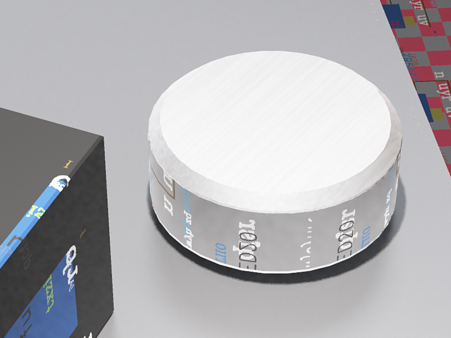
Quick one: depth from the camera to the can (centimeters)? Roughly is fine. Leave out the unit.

48

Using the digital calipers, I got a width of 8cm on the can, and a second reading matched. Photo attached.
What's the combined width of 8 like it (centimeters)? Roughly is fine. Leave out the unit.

64

